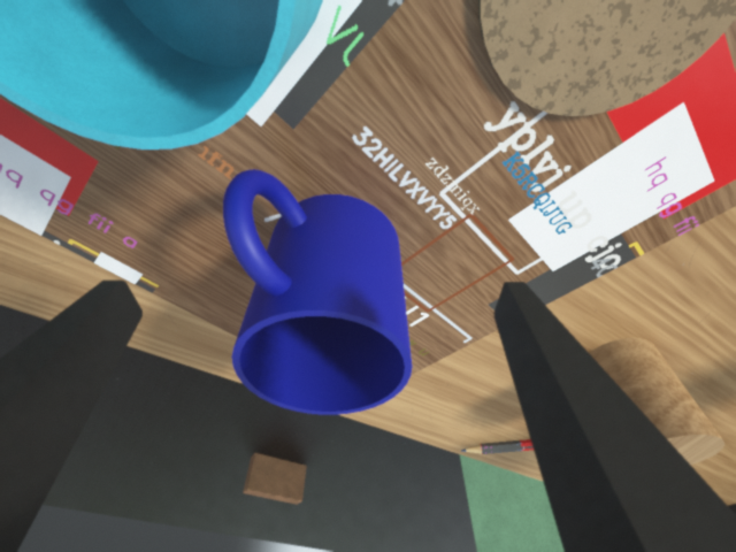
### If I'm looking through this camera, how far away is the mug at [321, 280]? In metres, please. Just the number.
0.136

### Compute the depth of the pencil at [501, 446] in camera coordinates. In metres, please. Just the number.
0.367

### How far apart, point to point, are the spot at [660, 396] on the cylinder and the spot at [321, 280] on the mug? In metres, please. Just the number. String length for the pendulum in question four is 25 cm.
0.233

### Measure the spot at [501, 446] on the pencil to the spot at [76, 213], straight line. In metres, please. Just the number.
0.395

